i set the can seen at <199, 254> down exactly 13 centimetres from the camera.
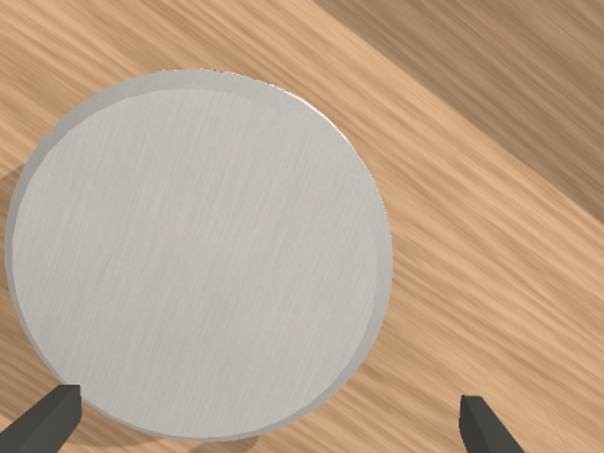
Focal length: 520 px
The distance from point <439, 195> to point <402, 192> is 1.2 centimetres.
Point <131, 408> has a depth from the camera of 14.1 centimetres.
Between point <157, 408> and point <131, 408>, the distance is 0.7 centimetres.
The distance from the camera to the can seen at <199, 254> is 13 centimetres.
